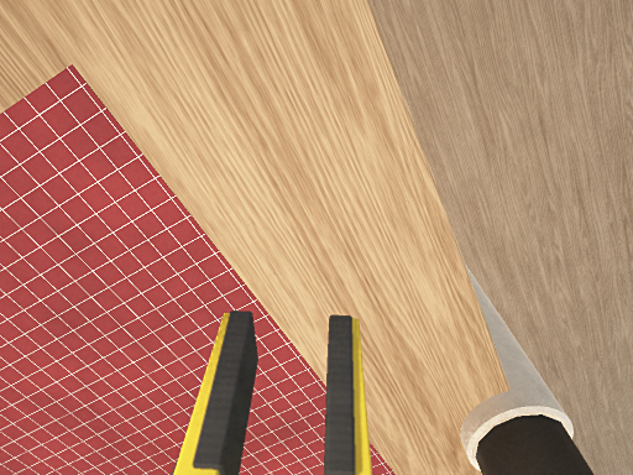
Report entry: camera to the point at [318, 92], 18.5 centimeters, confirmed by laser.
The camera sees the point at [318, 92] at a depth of 18.5 centimeters.
